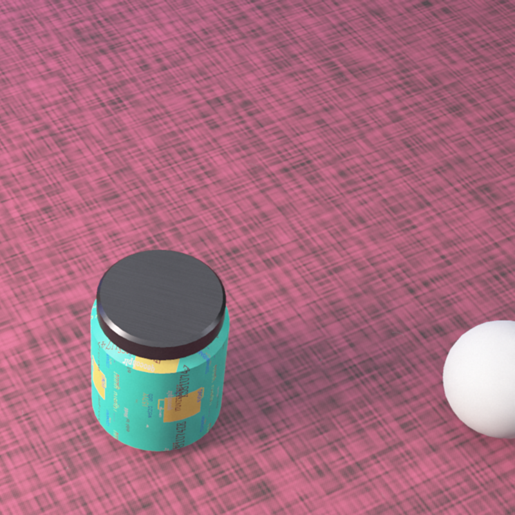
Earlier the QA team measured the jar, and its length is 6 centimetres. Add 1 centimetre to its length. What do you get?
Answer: 7 centimetres
